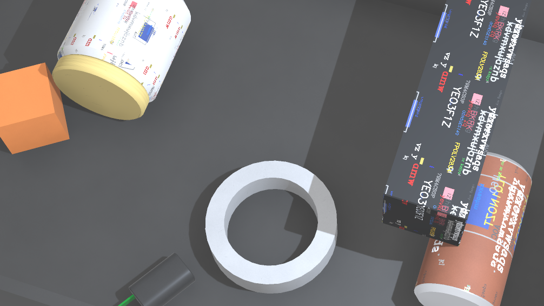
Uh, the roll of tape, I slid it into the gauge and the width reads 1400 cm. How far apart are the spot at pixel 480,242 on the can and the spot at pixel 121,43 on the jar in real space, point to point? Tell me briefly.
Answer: About 32.9 cm.
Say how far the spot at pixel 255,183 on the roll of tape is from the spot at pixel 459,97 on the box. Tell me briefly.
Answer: About 20.3 cm apart.
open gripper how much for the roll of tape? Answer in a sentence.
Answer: It looks closer to 10.6 cm, so I'd double-check that 1400 cm.
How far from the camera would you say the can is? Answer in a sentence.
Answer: Its depth is about 78.8 cm.
